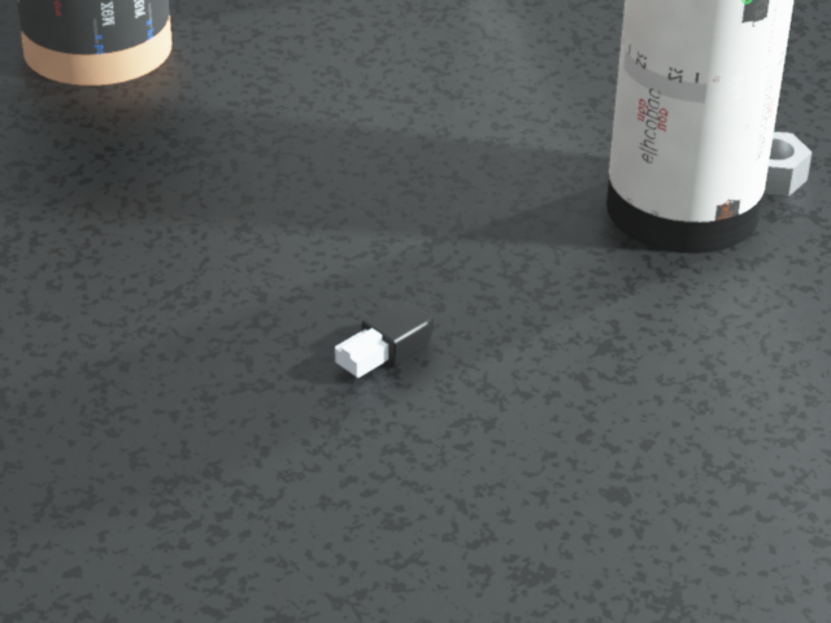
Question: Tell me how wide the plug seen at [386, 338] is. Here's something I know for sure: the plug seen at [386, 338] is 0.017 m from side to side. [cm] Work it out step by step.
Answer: Real size ≈ 1.7 cm (given)
So the width is 1.7 cm.
